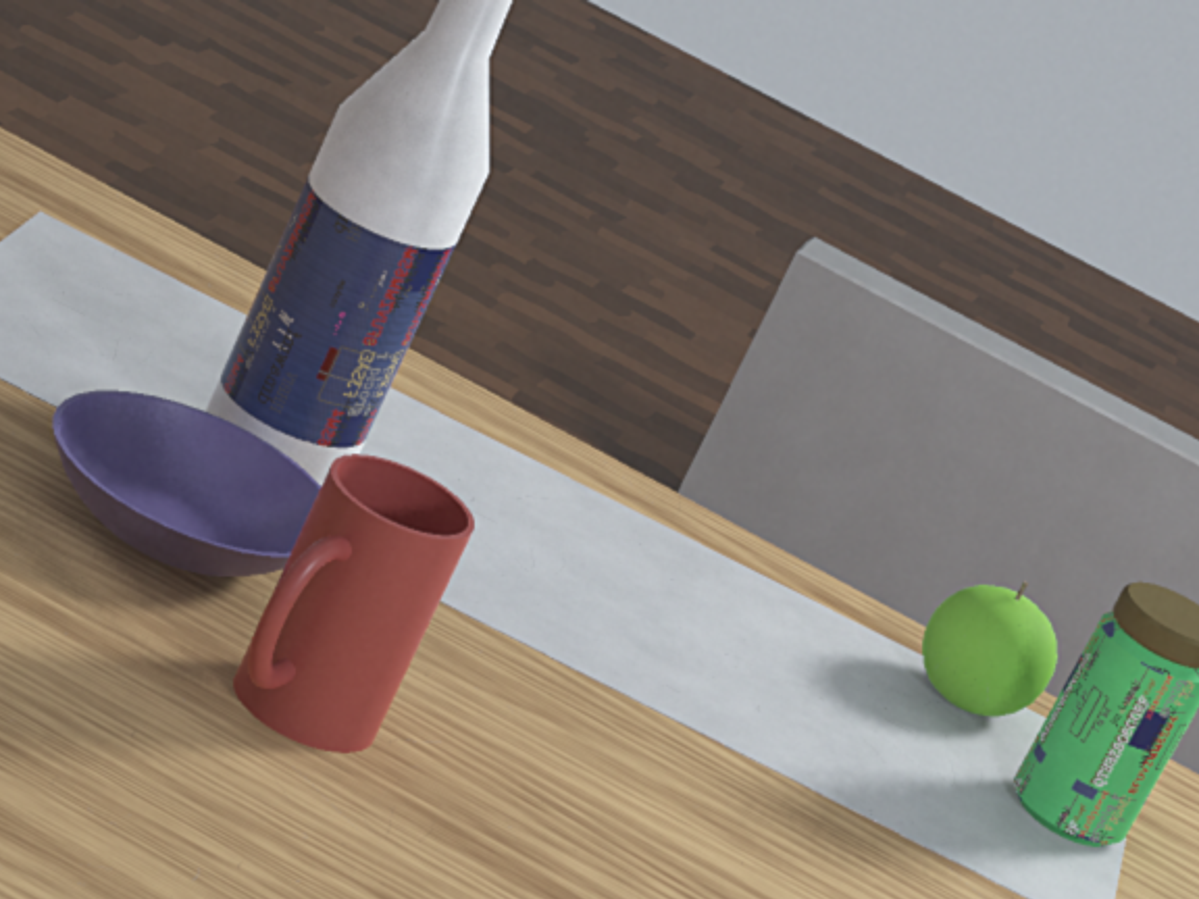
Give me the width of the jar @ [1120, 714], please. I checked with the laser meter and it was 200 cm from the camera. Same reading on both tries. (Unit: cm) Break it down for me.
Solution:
Depth = 200.0 cm (given)
Edges: (1066, 685), (1174, 744)
Span in the image = sqrt((1174 - 1066)**2 + (744 - 685)**2) = 123 px
Focal length ~ 4090 px
True span = depth * span in the image / focal length = 200.0 * 123 / 4090 = 6.0 cm
